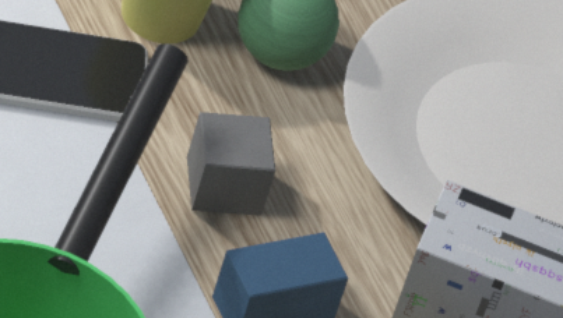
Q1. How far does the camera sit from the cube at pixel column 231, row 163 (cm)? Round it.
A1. 271

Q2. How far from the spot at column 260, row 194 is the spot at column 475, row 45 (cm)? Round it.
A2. 23

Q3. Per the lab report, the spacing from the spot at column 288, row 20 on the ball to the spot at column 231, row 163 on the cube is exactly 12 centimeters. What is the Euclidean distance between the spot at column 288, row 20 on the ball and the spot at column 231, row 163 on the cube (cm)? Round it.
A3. 12

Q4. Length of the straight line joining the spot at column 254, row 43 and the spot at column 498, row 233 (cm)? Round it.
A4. 31

